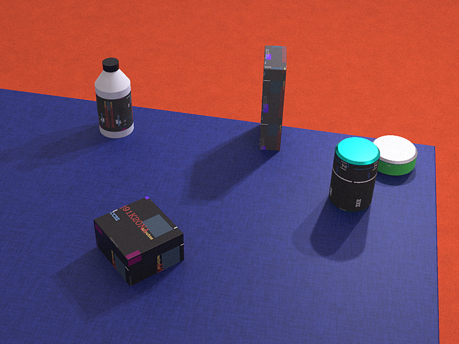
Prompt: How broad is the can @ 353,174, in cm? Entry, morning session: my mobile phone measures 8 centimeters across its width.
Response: 7 centimeters.

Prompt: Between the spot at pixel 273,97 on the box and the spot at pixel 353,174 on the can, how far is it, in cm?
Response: 22 centimeters.

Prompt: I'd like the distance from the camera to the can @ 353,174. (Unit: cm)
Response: 121 centimeters.

